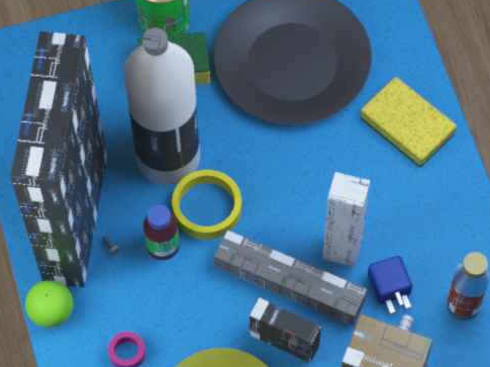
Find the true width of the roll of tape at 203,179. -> 9 cm.
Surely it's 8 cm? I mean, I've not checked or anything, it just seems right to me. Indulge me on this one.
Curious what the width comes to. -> 9 cm.
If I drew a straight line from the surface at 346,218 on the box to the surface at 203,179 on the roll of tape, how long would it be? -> 26 cm.
